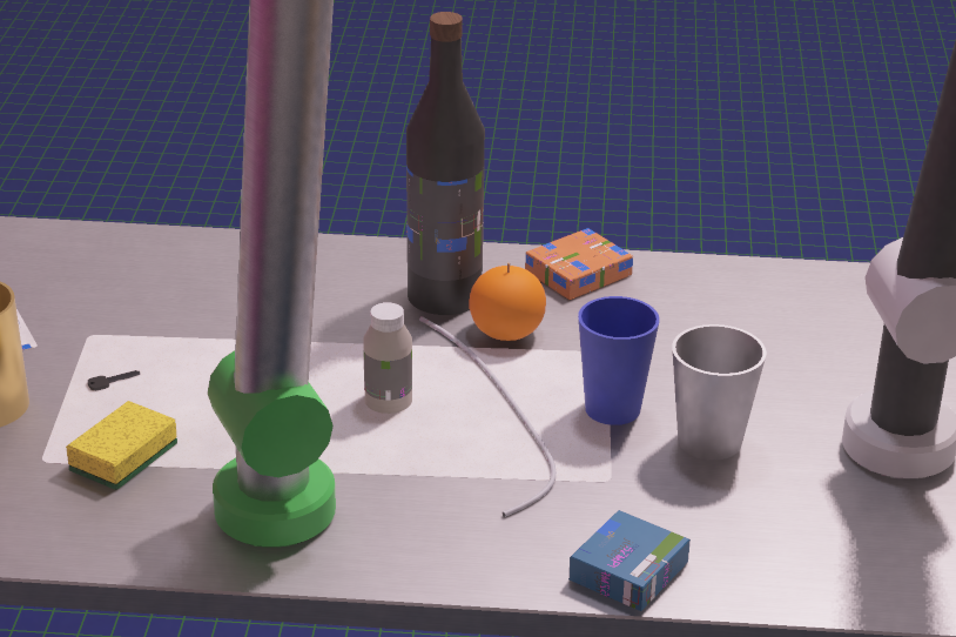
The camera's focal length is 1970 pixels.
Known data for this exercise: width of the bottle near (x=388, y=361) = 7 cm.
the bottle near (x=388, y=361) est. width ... 7 cm
